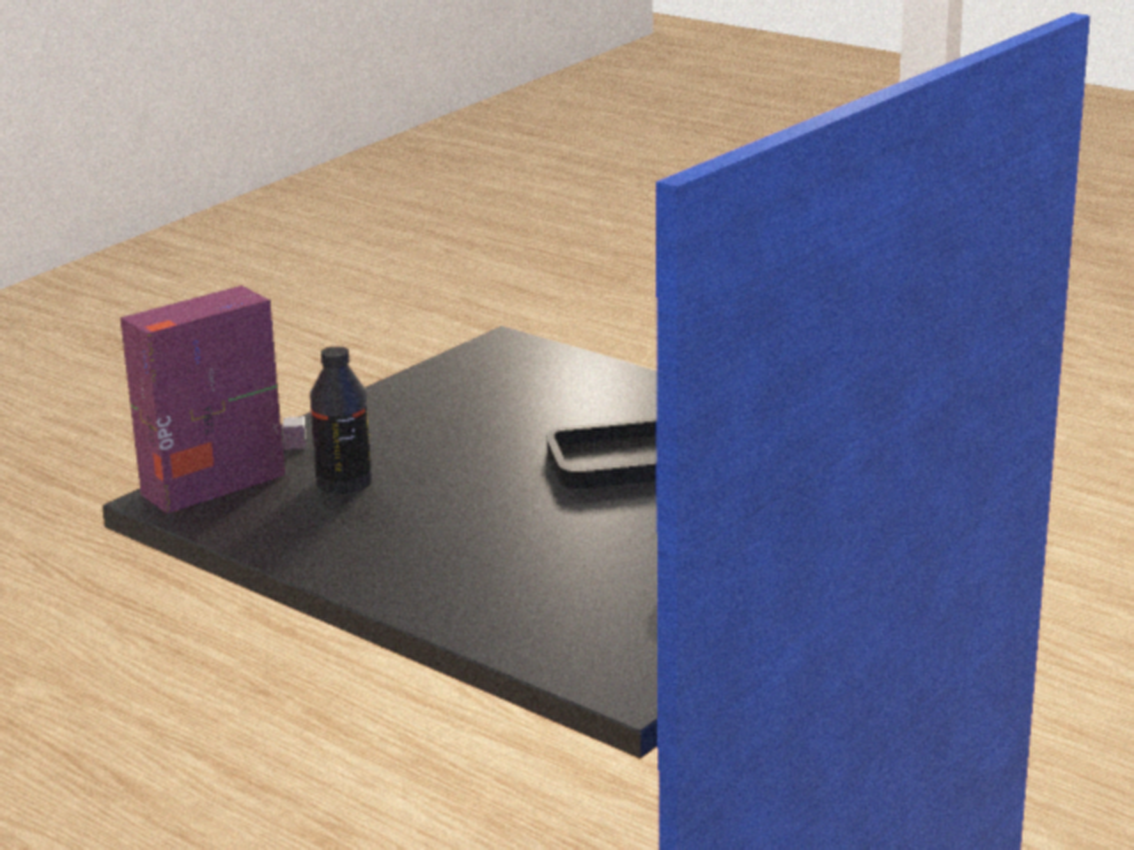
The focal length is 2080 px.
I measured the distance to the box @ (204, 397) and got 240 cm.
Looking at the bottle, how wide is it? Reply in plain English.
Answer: 6 cm wide.
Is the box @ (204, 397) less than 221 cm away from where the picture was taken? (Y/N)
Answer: N
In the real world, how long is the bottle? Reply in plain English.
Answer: 18 cm end to end.
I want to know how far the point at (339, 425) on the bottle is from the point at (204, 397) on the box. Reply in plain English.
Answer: Straight line: 16 cm.
